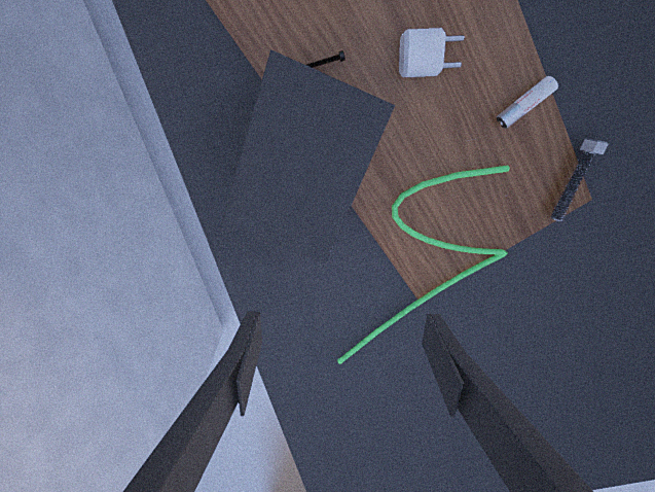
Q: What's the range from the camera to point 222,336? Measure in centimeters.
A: 123.3
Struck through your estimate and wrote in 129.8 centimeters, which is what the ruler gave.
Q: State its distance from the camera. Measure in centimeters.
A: 129.8
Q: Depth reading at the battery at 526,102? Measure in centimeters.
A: 30.4
